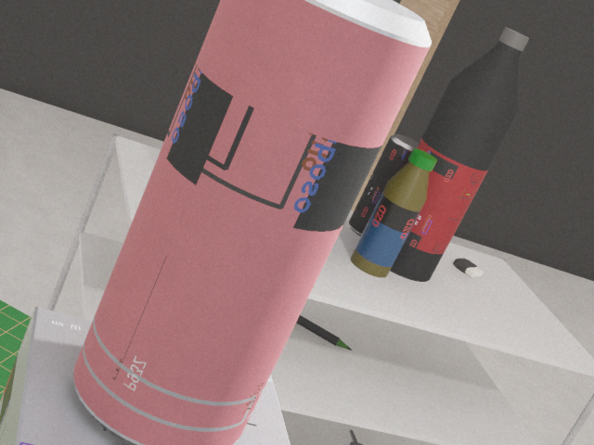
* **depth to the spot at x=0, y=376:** 547 millimetres
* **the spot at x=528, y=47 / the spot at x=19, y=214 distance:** 2180 millimetres
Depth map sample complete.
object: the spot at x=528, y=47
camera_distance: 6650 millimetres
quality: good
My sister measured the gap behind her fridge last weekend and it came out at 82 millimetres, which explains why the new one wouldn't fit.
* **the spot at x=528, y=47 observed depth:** 6650 millimetres
